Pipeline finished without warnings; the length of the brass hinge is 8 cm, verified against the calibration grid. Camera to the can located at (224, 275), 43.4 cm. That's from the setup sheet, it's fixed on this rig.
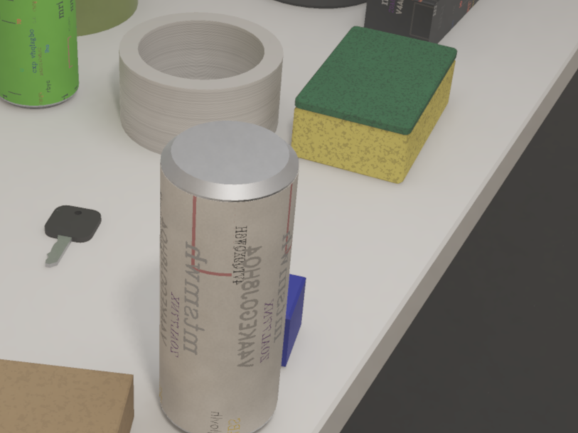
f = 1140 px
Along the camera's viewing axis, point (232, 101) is 65.1 cm out.
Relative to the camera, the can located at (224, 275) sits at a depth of 43.4 cm.
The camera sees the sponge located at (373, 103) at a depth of 65.8 cm.
